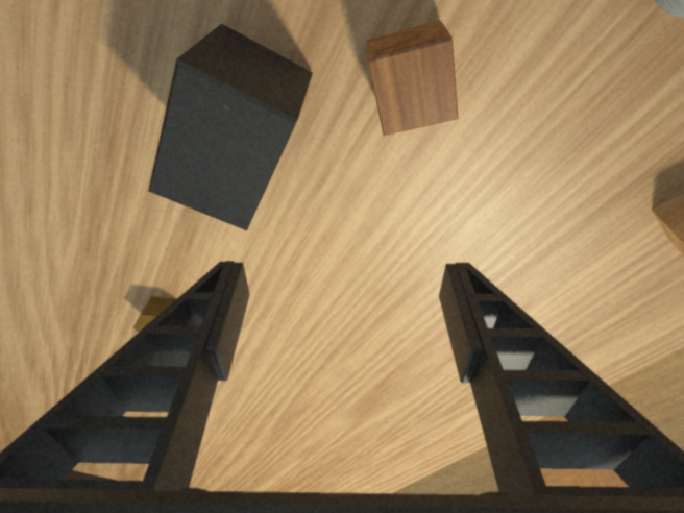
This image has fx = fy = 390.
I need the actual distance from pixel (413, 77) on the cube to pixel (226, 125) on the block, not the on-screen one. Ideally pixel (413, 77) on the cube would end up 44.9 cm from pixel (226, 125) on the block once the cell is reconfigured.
approximately 6.9 cm
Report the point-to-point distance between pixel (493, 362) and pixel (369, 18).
approximately 14.1 cm
